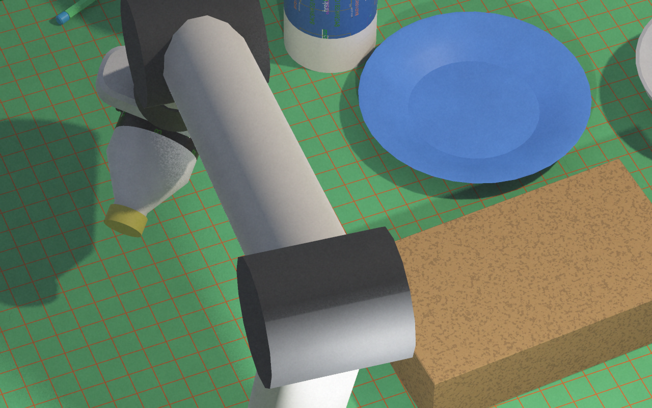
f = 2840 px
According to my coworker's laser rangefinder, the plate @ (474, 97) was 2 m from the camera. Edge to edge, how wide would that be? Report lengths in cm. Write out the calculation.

Depth = 200.0 cm (your figure)
Edge pixels: (358, 97), (591, 97)
Span in the image = 591 − 358 = 233 px
Physical span = depth × span in the image / focal length = 200.0 × 233 / 2840 = 16.4 cm
